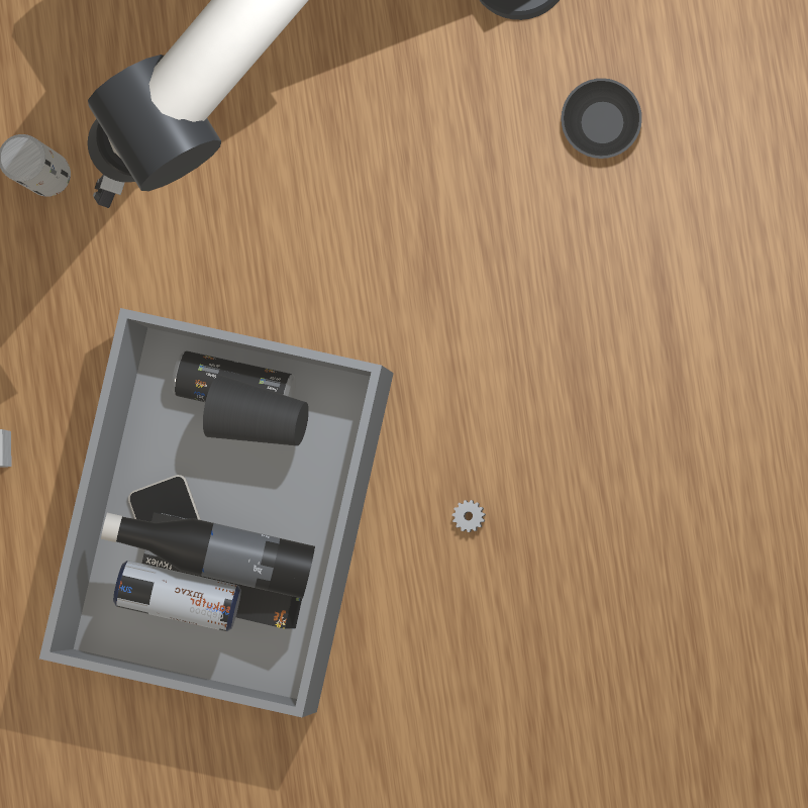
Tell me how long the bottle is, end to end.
I'd say 0.23 metres.
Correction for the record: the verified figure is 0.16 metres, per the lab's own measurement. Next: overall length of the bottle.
From what you told me, 0.16 metres.
